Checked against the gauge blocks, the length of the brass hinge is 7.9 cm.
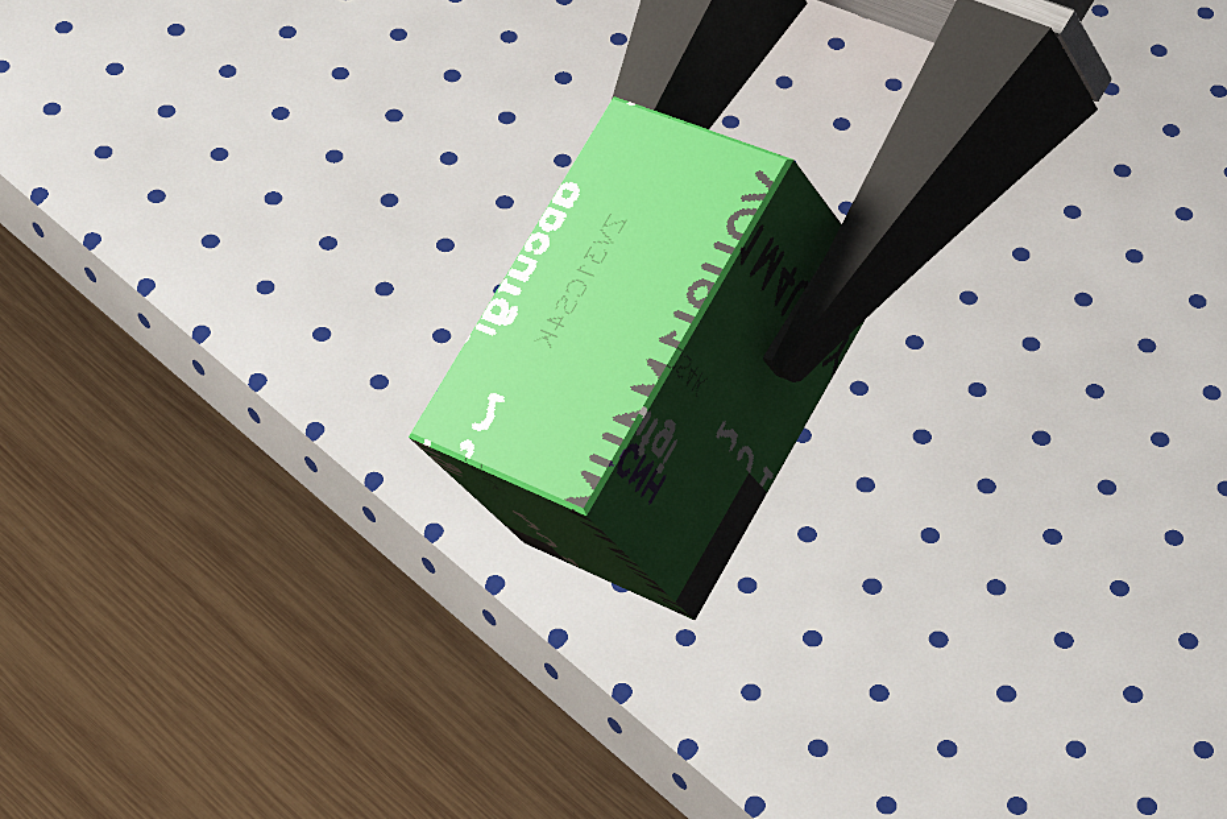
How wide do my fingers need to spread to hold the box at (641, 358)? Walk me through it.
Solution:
Distance ≈ 58.5 cm
Edges: (511, 268), (800, 431)
Apparent size = √((800 - 511)² + (431 - 268)²) = 332 px
Focal length ≈ 3250 px
True size = distance · apparent size / focal length = 58.5 · 332 / 3250 = 6.0 cm
